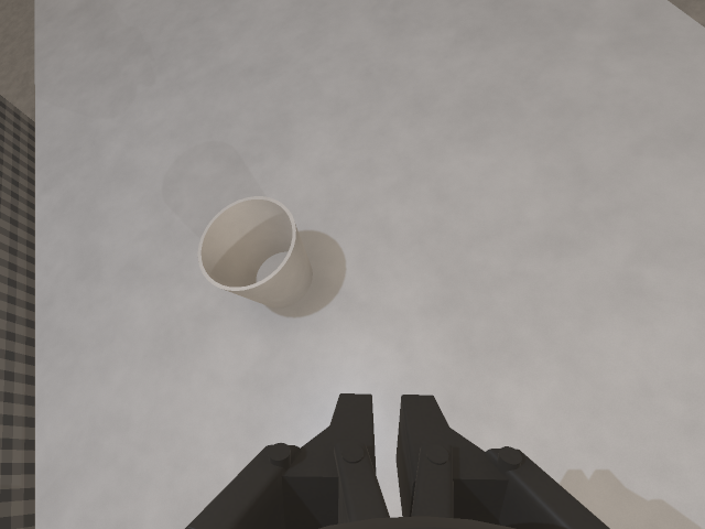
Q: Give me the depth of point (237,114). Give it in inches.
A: 20.8
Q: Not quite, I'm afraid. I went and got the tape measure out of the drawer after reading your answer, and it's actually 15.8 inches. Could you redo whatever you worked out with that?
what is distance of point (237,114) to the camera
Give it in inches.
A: 15.8
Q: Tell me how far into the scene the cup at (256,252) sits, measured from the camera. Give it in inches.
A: 12.3
